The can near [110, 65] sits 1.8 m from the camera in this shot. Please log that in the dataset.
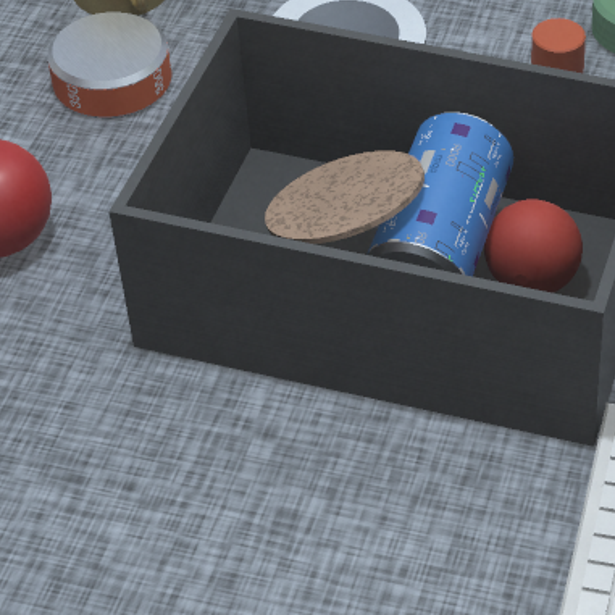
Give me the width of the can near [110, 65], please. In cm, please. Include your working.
Distance ≈ 180.0 cm, as given
Edges: (50, 75), (168, 55)
Span in pixels = √((168 - 50)² + (75 - 55)²) = 120 px
Focal length ≈ 1940 px
Real span = distance × span in pixels / focal length = 180.0 × 120 / 1940 = 11.1 cm
